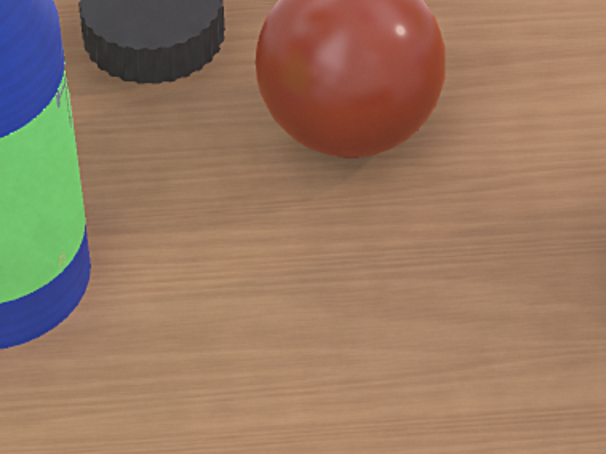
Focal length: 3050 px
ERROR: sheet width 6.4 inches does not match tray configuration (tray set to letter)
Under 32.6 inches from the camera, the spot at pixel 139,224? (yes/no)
yes
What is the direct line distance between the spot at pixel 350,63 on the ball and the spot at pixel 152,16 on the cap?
2.6 inches
